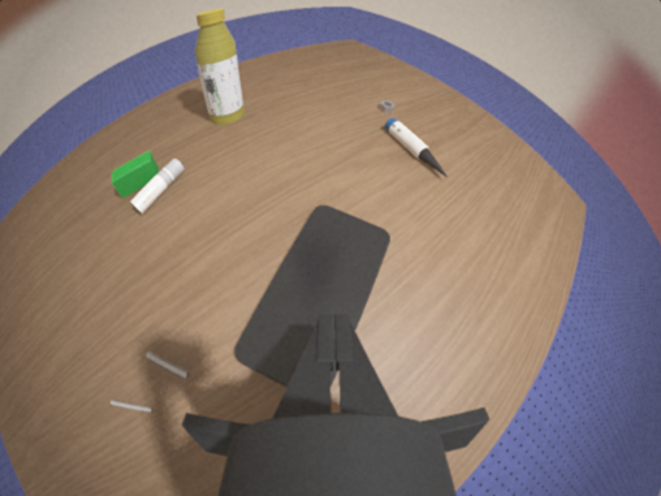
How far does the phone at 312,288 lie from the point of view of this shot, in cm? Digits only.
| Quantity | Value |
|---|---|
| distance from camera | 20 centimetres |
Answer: 20
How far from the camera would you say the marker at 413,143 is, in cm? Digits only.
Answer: 28.8
